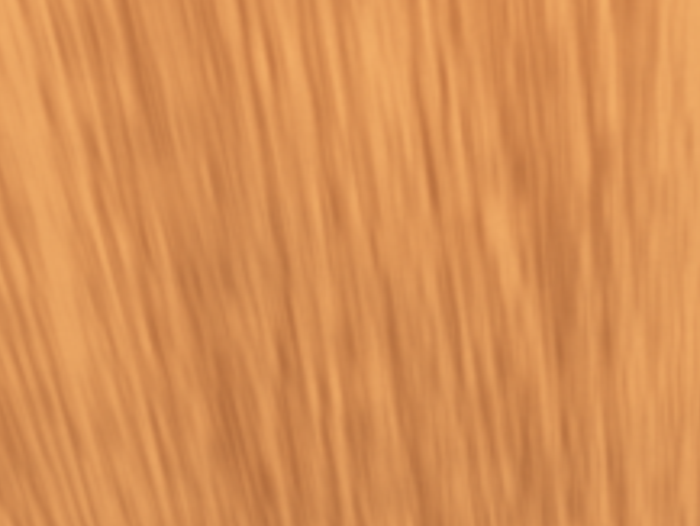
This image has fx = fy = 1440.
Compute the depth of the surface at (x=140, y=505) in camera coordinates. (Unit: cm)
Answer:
28.1 cm
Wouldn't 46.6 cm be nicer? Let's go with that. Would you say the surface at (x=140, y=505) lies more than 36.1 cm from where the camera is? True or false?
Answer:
false
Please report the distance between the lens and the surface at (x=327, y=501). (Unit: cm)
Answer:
28.7 cm
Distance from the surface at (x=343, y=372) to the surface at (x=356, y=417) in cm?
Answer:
1.1 cm
